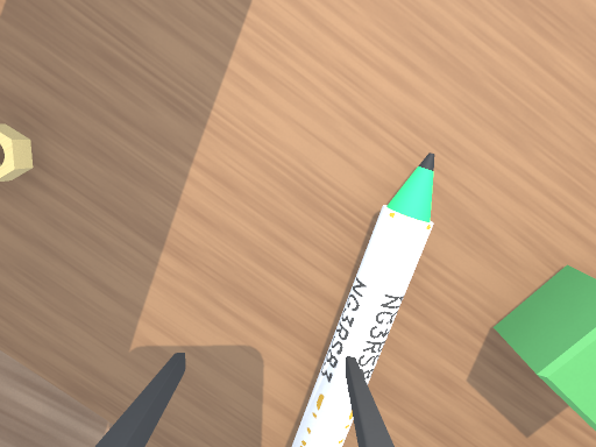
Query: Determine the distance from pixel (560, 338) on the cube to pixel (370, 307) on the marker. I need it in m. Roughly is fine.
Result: ~0.05 meters
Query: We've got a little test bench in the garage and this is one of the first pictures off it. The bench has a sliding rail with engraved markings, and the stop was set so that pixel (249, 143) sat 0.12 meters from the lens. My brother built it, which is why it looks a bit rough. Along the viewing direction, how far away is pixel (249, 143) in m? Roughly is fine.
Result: 0.12 meters
